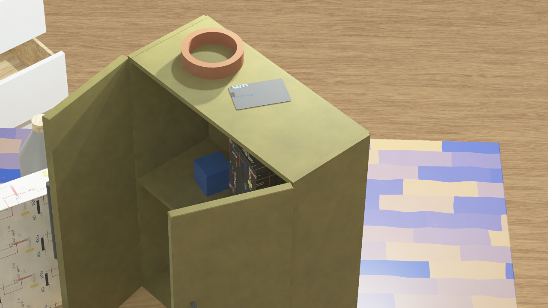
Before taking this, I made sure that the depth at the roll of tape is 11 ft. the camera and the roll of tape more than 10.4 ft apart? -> Yes
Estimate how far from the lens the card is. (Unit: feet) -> 11 ft
